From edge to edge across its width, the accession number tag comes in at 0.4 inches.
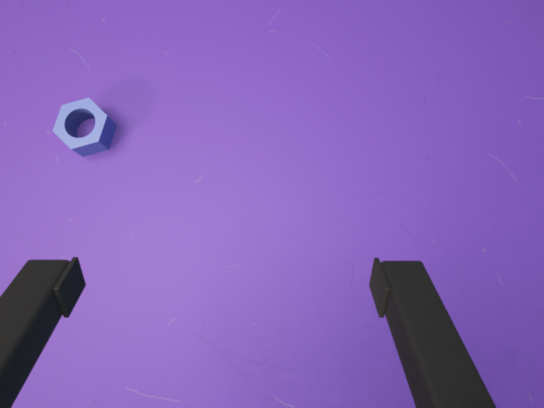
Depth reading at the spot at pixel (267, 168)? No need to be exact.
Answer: 11 inches
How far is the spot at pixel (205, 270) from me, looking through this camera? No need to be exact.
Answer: 11 inches
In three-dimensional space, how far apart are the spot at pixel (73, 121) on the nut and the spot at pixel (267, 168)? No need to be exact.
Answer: 5 inches
